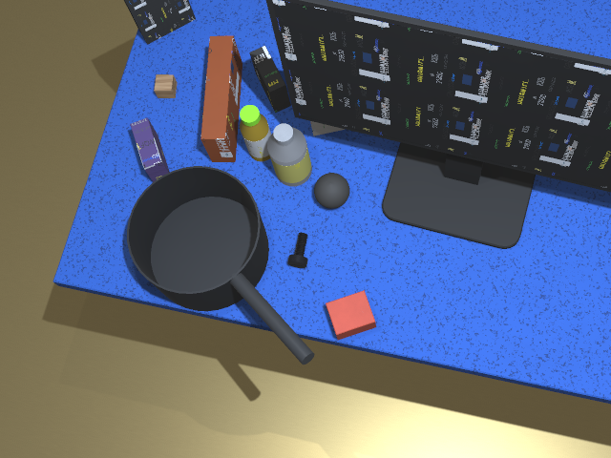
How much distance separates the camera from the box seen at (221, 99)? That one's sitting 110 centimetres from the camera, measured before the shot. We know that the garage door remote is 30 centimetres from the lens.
110 centimetres

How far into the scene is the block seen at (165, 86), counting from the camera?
~117 centimetres

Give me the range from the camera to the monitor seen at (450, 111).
~91.7 centimetres

